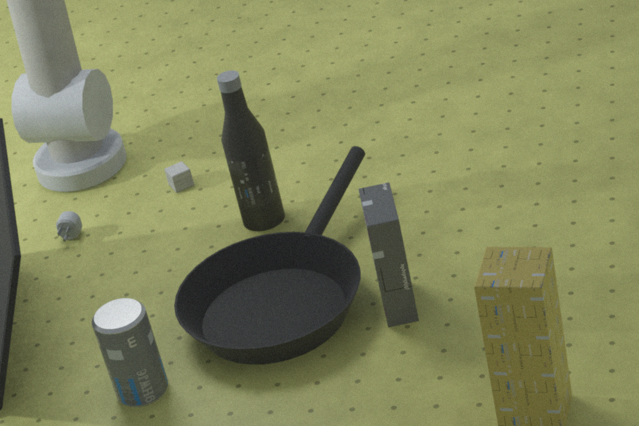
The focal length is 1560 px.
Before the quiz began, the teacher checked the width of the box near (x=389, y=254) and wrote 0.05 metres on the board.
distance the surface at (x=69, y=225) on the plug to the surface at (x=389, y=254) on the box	0.71 metres
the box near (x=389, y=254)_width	0.05 metres
